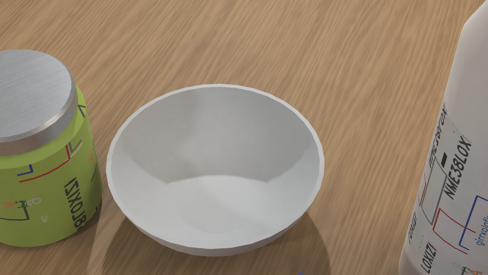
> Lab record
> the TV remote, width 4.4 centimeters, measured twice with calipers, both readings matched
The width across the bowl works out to 13.7 centimeters.
